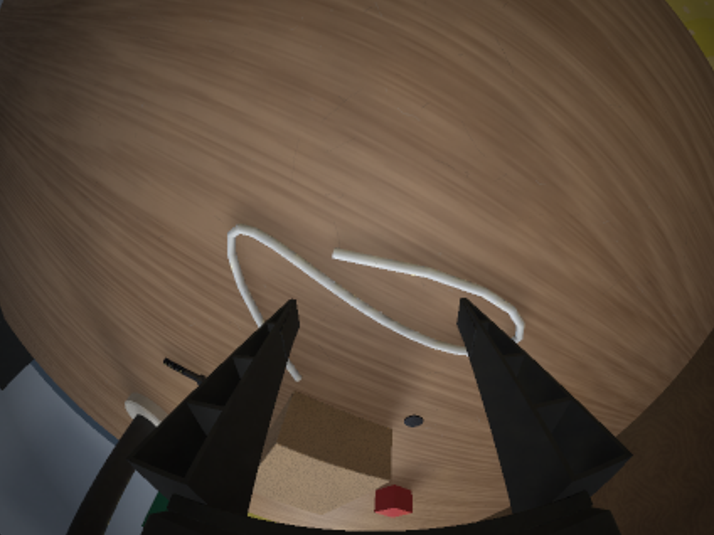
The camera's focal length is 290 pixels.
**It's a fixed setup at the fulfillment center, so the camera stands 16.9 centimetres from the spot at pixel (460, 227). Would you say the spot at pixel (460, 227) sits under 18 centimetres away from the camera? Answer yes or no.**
Yes

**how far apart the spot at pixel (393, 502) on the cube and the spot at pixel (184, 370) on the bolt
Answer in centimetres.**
30 centimetres

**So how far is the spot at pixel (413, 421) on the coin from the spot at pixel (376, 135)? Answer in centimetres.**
I get 24.3 centimetres.

